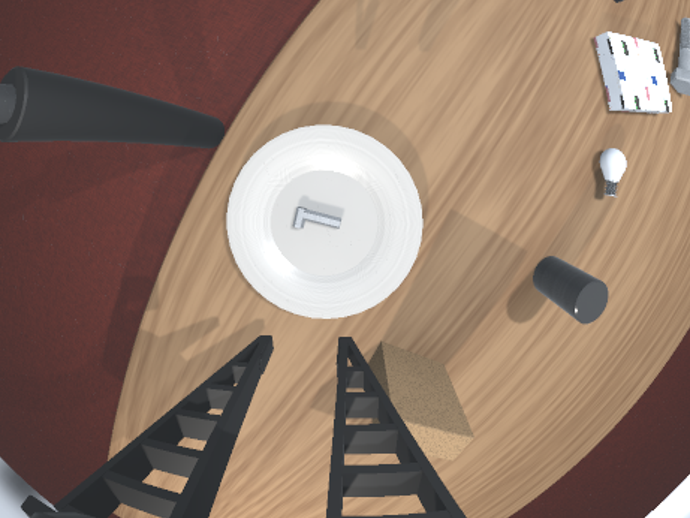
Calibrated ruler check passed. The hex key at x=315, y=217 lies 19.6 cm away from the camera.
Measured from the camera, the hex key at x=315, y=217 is 19.6 cm away.
